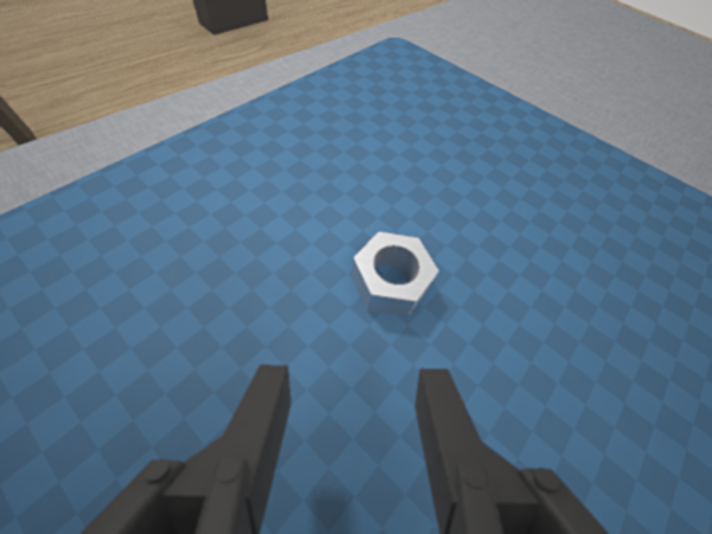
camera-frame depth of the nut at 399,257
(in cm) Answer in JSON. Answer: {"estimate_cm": 18}
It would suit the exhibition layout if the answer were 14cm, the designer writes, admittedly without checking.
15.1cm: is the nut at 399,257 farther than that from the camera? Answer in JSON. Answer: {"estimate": true}
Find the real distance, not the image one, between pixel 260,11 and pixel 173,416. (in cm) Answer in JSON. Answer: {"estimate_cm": 283.9}
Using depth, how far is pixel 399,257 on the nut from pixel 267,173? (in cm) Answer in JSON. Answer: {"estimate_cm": 11.1}
